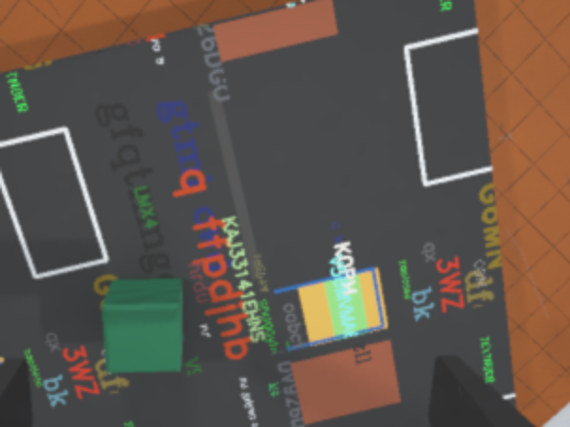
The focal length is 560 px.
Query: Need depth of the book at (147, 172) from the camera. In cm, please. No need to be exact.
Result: 16 centimetres.
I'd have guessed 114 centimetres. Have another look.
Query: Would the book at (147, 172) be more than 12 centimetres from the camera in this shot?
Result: Yes.
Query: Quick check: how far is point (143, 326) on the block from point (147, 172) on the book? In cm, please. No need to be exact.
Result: 4 centimetres.
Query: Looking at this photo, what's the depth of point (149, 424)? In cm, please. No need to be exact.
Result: 18 centimetres.
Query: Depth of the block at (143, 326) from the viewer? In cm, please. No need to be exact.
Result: 15 centimetres.
